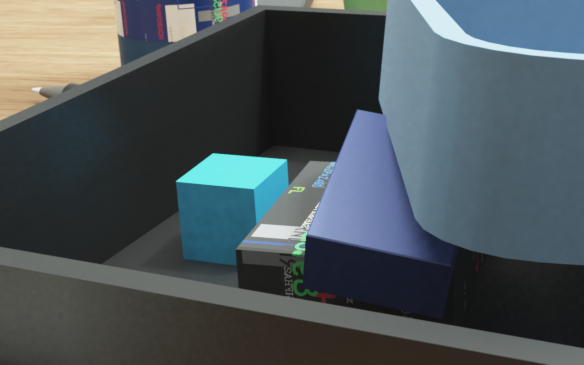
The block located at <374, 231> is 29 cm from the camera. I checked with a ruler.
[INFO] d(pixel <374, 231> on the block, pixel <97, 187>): 12 cm.
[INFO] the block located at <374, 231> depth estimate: 29 cm.
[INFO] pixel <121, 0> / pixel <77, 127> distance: 21 cm.
